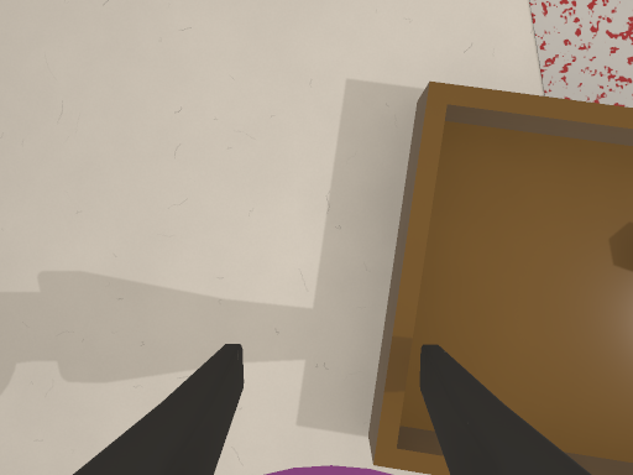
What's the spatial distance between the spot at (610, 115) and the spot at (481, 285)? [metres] 0.068 m
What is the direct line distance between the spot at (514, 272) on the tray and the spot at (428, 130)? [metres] 0.061 m
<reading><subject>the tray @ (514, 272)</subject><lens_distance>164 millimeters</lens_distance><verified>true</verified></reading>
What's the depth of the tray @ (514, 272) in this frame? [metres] 0.164 m
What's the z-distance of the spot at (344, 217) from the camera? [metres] 0.17 m
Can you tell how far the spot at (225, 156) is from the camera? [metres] 0.171 m
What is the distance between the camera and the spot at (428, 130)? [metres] 0.146 m
